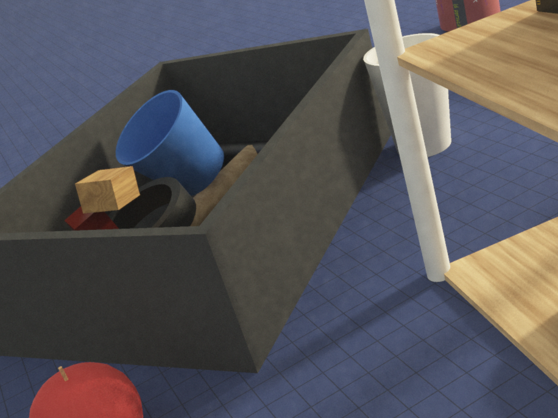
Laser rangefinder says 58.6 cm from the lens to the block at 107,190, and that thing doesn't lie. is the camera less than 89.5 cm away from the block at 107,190 yes
